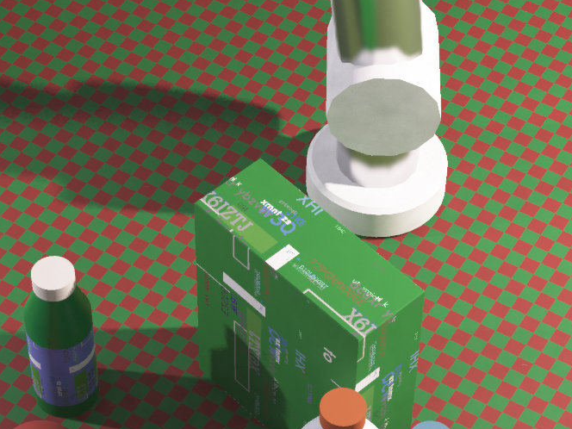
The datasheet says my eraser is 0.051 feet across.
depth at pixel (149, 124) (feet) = 6
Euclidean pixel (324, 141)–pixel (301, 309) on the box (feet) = 1
